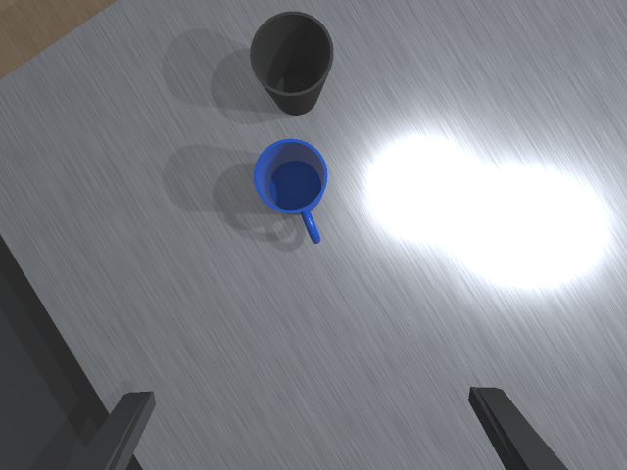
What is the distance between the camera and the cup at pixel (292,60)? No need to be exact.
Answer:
Roughly 45 cm
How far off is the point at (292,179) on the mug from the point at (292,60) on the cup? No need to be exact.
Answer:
Roughly 14 cm
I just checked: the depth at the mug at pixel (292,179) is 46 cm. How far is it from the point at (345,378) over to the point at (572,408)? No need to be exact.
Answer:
Roughly 26 cm
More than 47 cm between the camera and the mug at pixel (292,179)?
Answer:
No
